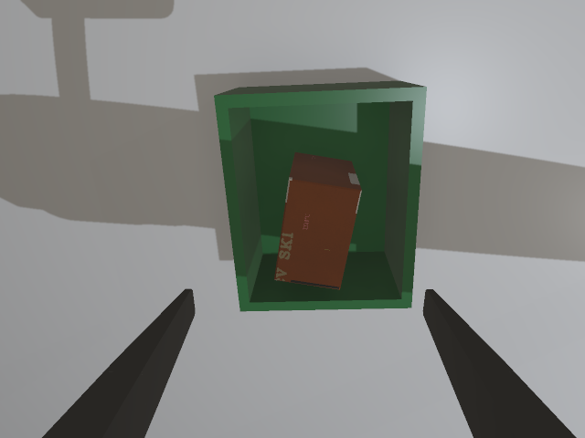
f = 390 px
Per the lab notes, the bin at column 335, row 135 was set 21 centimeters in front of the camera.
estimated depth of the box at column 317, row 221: 17 centimeters
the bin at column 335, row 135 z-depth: 21 centimeters
